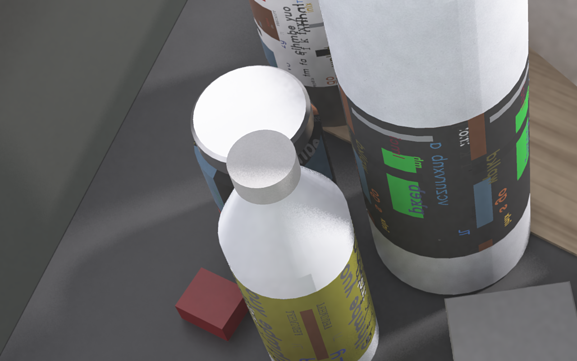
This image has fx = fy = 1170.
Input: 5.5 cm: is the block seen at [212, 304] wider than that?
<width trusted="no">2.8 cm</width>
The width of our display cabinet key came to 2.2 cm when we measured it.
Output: No
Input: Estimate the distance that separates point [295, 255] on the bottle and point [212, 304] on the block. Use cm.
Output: 13.9
